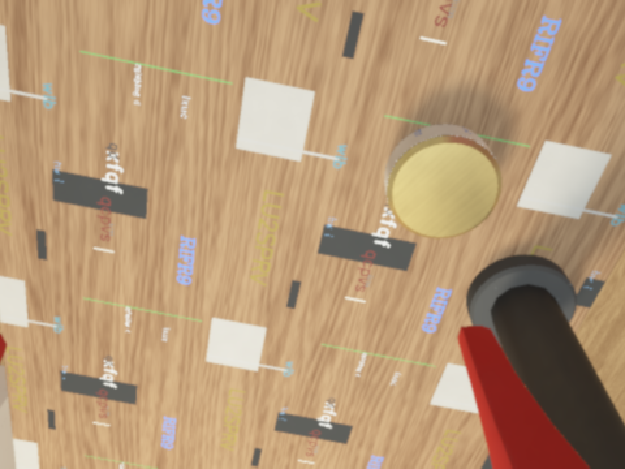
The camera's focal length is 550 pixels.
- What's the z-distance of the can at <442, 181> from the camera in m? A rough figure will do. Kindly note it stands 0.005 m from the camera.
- About 0.41 m, going by the photo. Is 0.005 m a typo?
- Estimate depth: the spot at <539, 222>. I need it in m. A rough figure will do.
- 0.46 m
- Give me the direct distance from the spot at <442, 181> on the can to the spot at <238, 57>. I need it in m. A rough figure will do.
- 0.18 m
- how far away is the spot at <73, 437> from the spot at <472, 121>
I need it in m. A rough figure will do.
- 0.54 m
